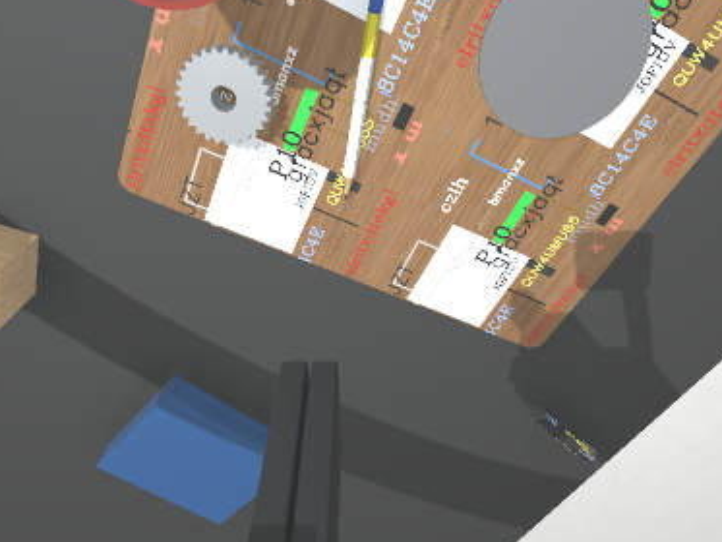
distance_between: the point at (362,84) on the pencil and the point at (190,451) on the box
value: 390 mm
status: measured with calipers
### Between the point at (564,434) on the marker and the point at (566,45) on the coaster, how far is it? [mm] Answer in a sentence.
A straight line from the point at (566,45) on the coaster to the point at (564,434) on the marker would be 370 mm long.

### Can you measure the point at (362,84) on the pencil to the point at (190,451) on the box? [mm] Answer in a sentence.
The point at (362,84) on the pencil and the point at (190,451) on the box are 390 mm apart.

